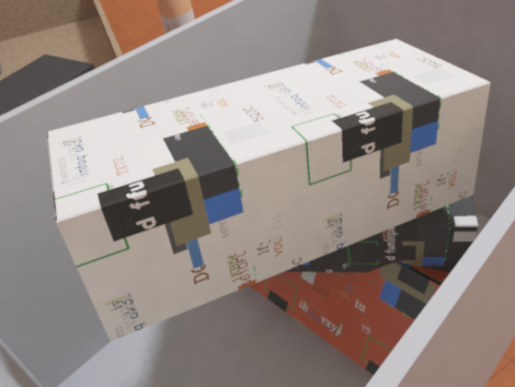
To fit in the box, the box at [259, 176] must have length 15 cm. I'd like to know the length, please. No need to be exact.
Somewhere around 21 cm.
